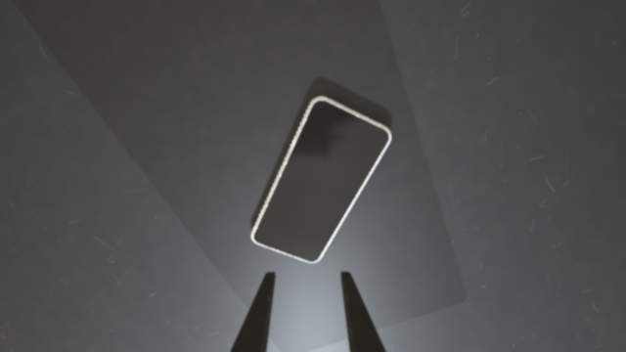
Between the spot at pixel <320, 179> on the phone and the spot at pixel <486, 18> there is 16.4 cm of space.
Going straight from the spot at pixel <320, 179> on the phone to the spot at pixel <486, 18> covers 16.4 cm.
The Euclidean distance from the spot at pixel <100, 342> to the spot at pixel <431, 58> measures 44.7 cm.
